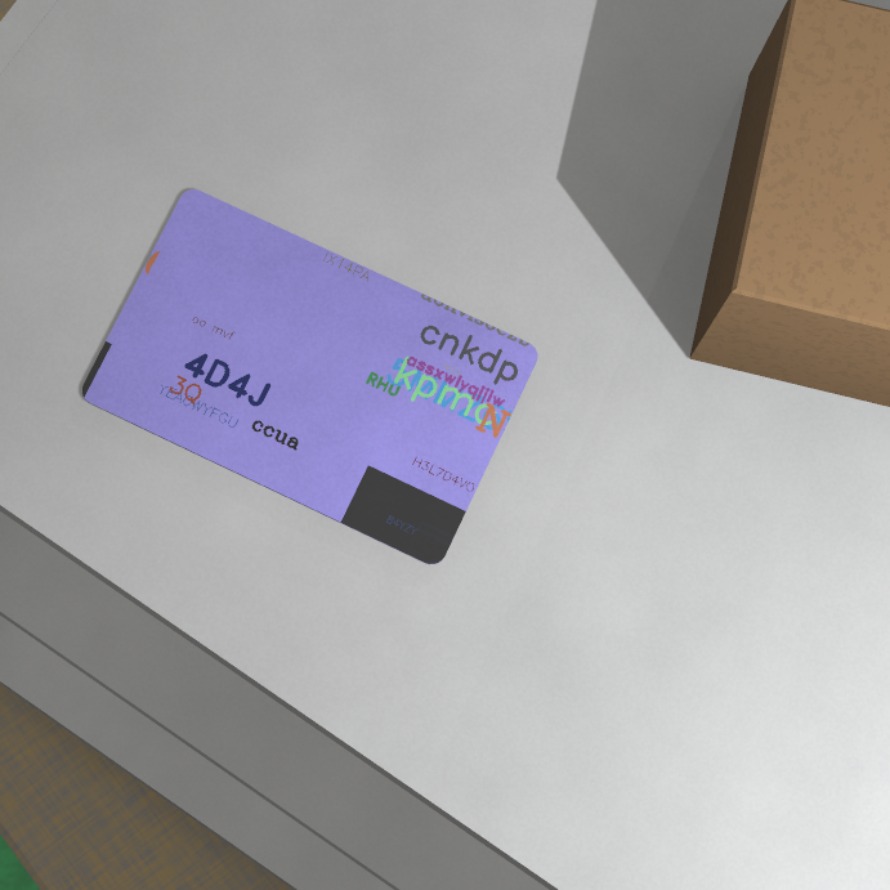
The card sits 60 cm from the camera.
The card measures 5 cm across.
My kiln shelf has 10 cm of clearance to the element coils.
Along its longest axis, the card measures 9 cm.
